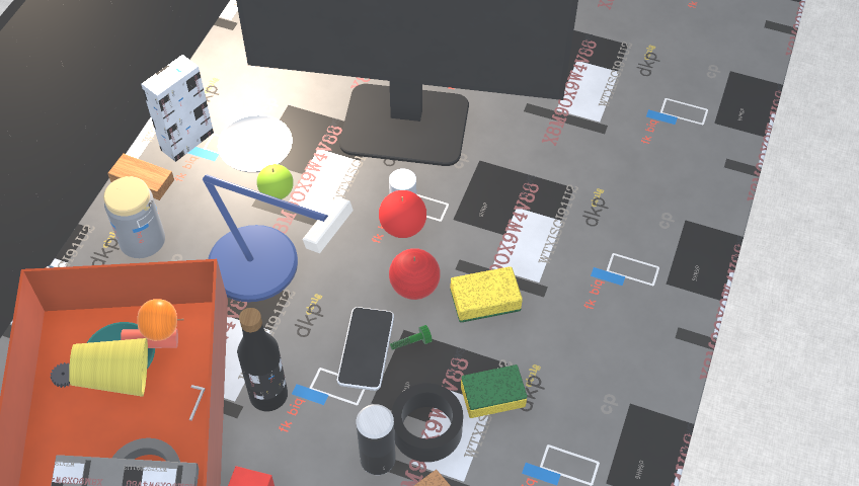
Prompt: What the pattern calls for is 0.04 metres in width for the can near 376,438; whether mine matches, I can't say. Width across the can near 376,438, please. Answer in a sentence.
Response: Edge to edge, the can near 376,438 spans 0.05 metres.

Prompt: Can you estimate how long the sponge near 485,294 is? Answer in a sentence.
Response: The true length of the sponge near 485,294, not its pixel size, is 0.11 metres.

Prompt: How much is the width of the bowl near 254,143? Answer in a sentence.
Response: For the bowl near 254,143, the width is 0.13 metres.

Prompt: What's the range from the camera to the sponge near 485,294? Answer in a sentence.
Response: Relative to the camera, the sponge near 485,294 sits at a depth of 1.83 metres.

